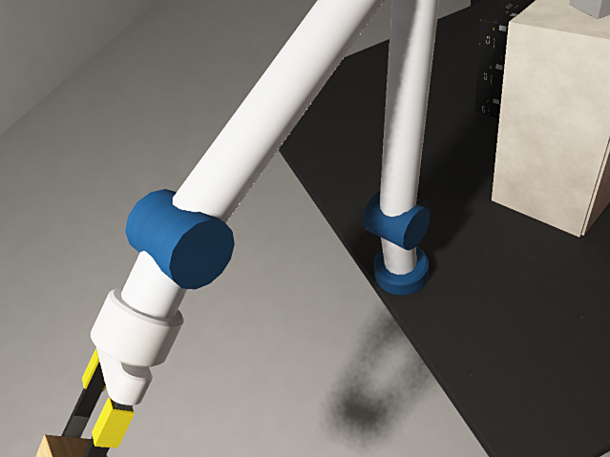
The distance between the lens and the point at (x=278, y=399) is 1.39 m.
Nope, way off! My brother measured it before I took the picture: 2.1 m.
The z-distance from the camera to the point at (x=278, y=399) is 2.1 m.
